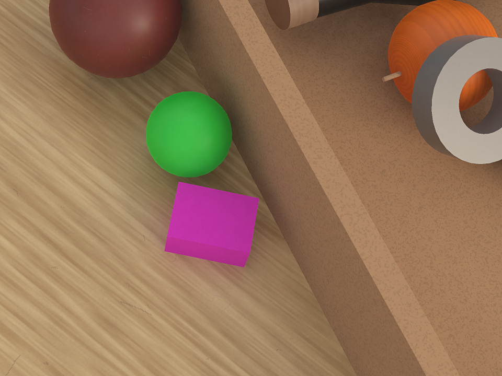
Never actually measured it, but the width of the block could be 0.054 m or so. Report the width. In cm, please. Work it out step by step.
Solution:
Depth ≈ 46.8 cm
Opposite edges: (171, 216), (252, 232)
Apparent size = √((252 − 171)² + (232 − 216)²) = 83 px
Focal length ≈ 980 px
Physical size = depth × apparent size / focal length = 46.8 × 83 / 980 = 4.0 cm
